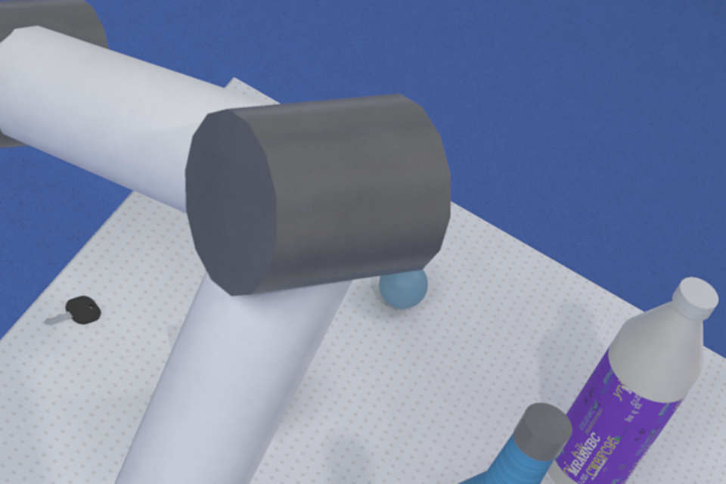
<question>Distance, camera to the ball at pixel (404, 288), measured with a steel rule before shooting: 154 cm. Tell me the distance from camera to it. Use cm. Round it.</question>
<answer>154 cm.</answer>
